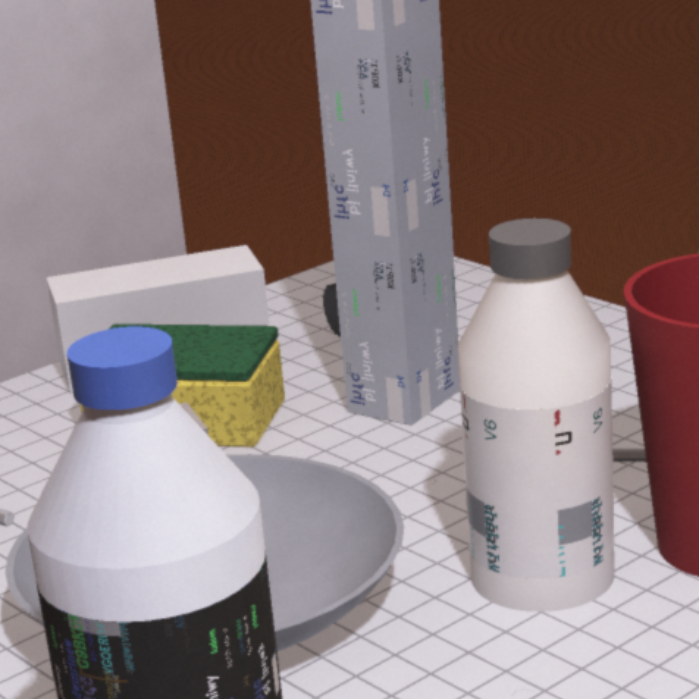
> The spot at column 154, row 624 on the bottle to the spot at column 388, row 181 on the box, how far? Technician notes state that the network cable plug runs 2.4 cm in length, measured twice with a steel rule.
35.4 cm.
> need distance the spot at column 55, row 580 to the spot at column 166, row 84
398.1 cm.
